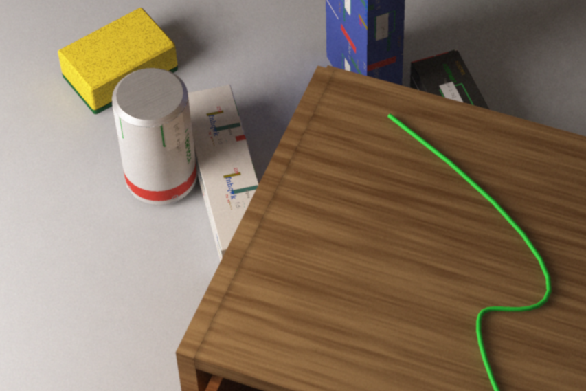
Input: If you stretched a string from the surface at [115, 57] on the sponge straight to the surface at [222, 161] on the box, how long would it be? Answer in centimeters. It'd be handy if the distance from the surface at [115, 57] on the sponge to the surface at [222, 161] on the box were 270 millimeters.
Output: around 16cm
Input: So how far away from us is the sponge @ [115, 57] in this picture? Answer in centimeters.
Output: around 168cm
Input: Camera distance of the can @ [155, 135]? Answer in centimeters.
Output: around 154cm
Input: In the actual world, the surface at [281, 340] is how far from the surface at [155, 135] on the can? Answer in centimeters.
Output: around 30cm
